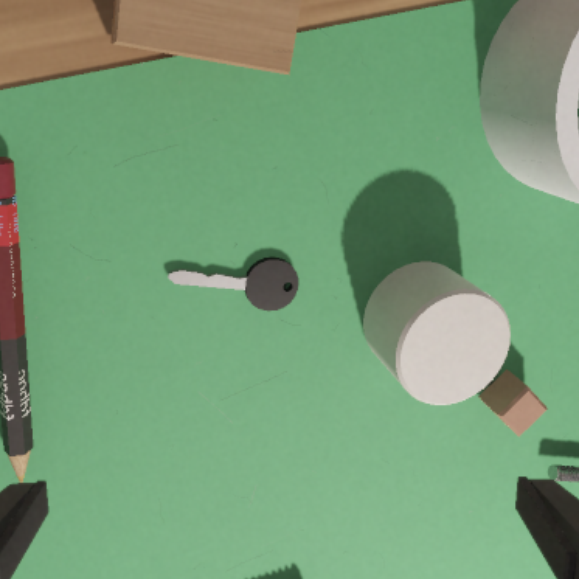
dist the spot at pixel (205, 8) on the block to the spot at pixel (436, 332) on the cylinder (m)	0.143
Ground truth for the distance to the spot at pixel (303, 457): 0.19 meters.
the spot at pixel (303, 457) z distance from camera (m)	0.19
